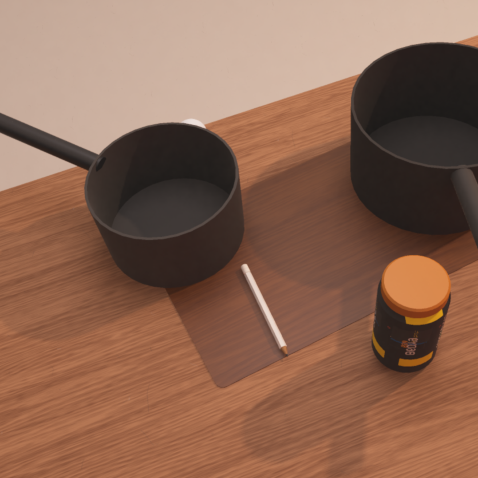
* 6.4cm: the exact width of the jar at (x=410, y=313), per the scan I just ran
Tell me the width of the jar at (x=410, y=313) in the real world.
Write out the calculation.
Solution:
Actual span ≈ 6.4 cm (as stated)
So the width is 6.4 cm.
